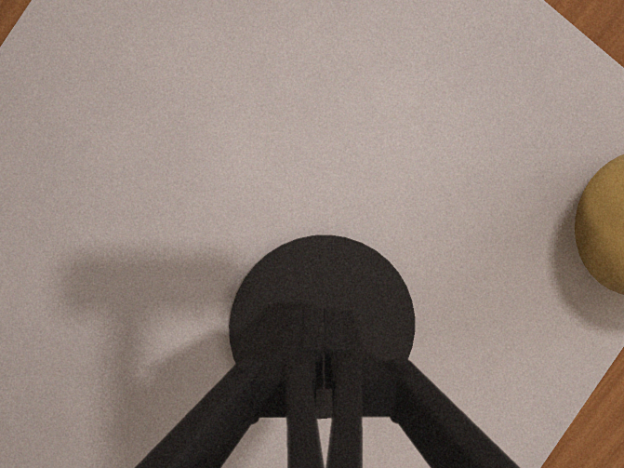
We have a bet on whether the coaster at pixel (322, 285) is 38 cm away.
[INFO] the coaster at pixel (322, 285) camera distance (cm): 17.4
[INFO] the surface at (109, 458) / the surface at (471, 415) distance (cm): 19.9
